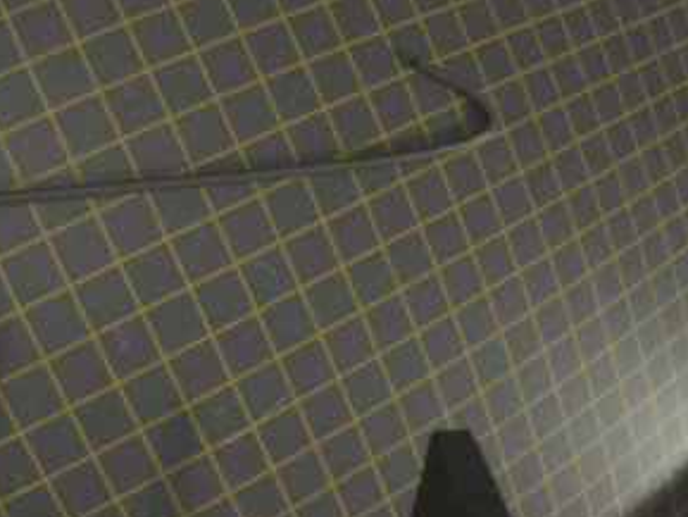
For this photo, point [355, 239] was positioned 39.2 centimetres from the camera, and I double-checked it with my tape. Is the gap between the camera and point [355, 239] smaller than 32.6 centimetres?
no

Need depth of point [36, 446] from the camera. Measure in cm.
32.5 centimetres.

